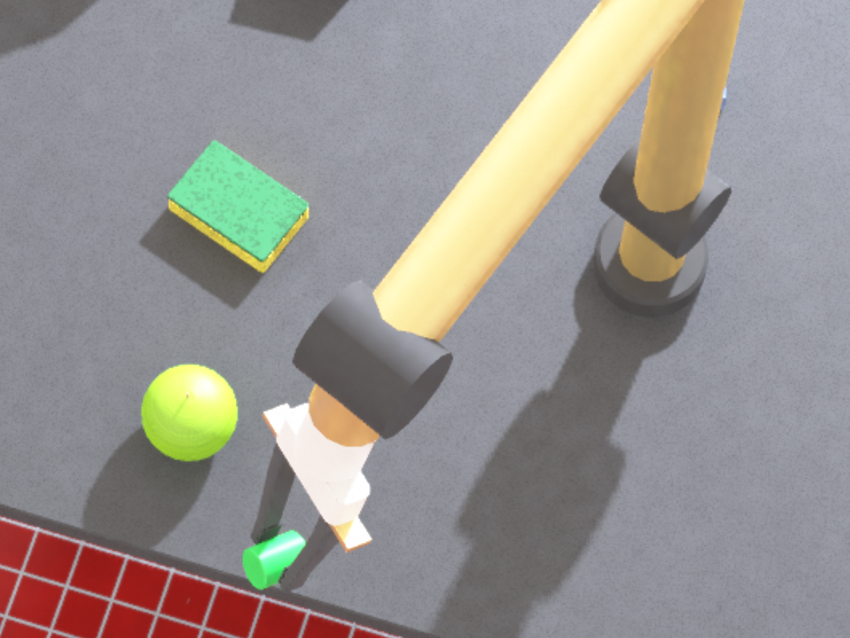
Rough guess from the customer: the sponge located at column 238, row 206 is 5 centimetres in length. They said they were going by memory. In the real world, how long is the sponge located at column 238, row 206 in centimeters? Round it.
11 centimetres.
